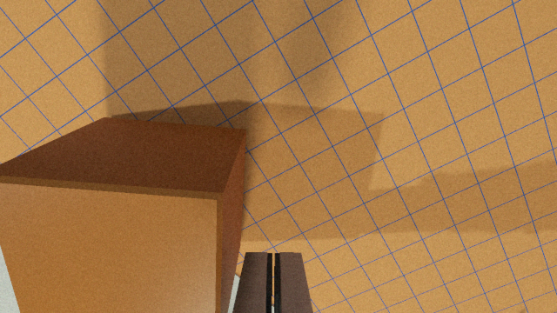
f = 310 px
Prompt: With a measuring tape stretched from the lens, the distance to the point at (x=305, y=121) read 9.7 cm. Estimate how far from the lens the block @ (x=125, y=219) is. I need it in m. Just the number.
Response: 0.058

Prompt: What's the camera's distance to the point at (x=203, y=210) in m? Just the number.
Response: 0.057

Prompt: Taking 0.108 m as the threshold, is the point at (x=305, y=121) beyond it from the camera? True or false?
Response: False.

